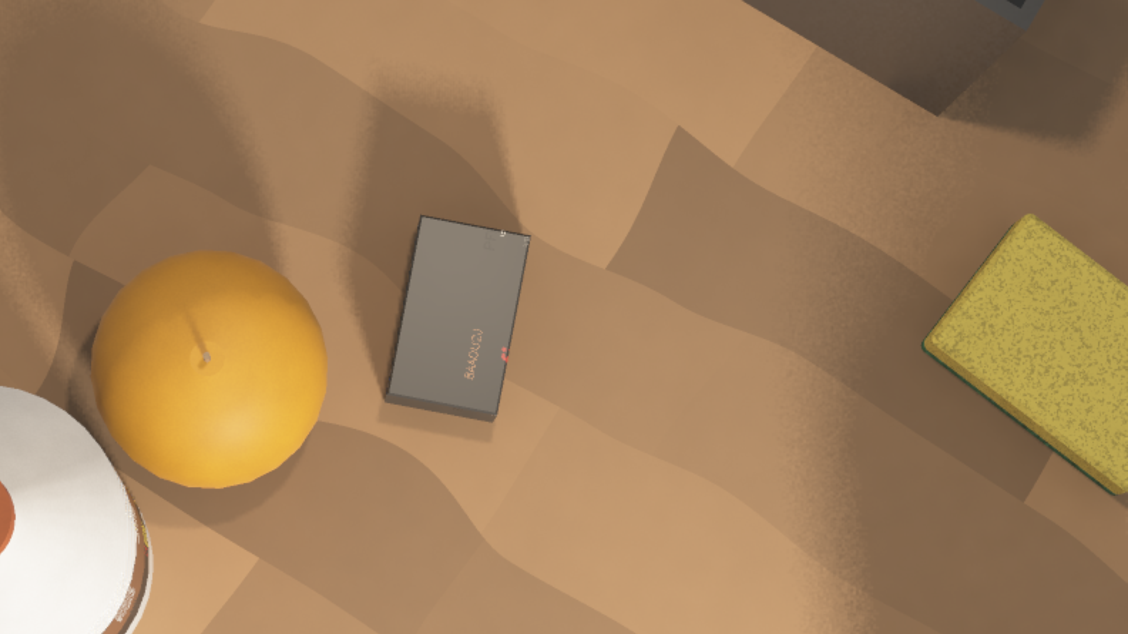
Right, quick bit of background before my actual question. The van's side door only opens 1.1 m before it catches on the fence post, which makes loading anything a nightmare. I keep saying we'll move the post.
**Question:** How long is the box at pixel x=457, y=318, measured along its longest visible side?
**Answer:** 0.07 m.

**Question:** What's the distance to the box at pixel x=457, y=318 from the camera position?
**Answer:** 1.37 m.

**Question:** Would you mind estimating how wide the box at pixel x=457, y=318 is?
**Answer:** 0.04 m.

